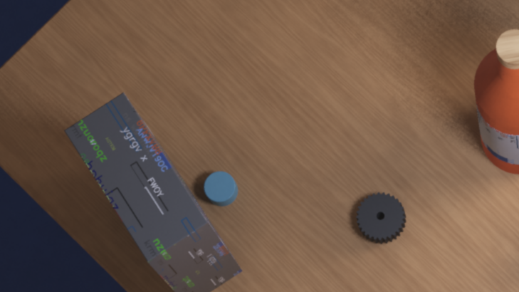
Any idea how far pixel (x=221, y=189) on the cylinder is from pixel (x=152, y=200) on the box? About 21 centimetres apart.
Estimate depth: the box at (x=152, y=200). About 194 centimetres from the camera.
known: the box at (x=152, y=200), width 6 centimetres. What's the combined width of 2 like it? Going by the figure you gave, it's 12 centimetres.
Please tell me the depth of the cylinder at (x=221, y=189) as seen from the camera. The depth is 201 centimetres.
